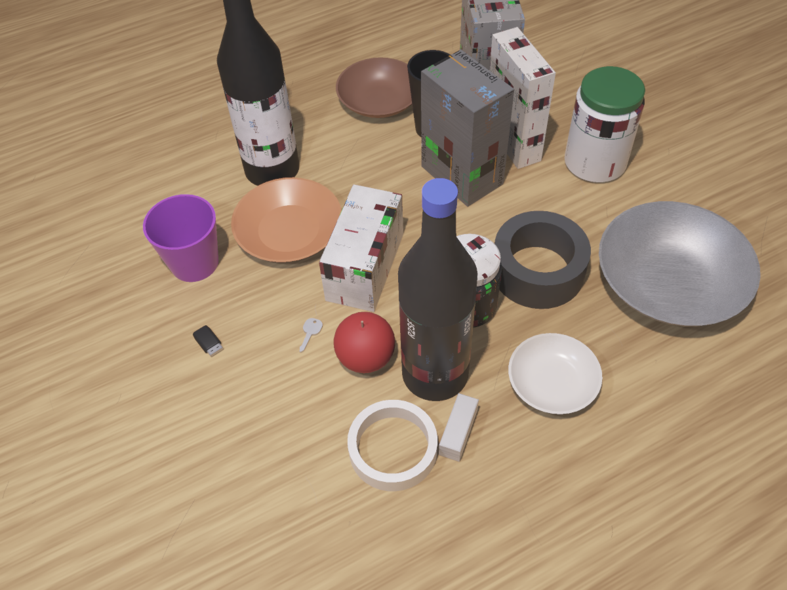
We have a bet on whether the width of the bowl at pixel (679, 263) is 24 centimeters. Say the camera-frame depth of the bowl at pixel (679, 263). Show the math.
True size ≈ 18.4 cm
Edges: (599, 244), (759, 284)
Size in pixels = sqrt((759 - 599)^2 + (284 - 244)^2) = 165 px
Focal length ≈ 820 px
Distance from the camera = focal length * true size / size in pixels = 820 * 18.4 / 165 = 91.4 cm
